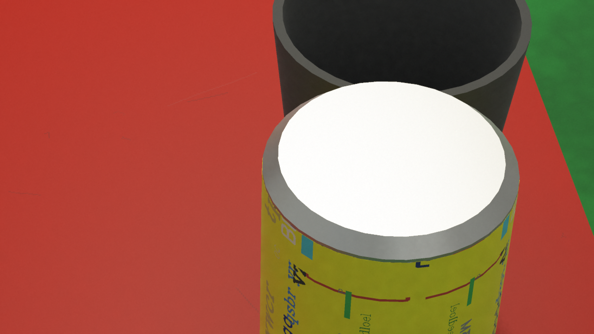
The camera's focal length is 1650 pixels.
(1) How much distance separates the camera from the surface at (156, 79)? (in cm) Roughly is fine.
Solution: 63cm
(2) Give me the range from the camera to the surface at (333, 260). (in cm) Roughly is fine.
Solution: 40cm
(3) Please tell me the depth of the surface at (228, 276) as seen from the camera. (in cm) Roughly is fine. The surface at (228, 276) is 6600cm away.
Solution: 6600cm can't be right. It looks like about 55cm.
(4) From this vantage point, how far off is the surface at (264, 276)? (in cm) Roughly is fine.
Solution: 44cm
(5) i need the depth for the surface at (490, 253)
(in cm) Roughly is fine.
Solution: 41cm
